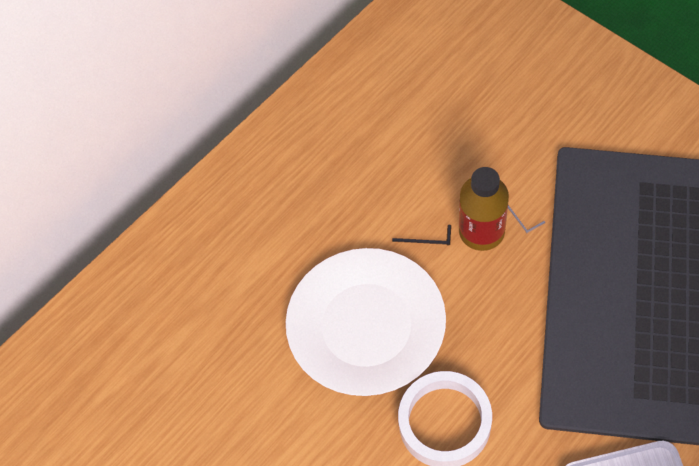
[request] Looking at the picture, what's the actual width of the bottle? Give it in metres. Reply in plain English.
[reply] It's about 0.05 m across.
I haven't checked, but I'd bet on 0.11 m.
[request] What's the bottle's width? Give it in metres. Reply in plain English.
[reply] 0.05 m wide.
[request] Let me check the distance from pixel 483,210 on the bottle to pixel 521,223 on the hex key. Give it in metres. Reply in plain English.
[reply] Somewhere around 0.1 m.
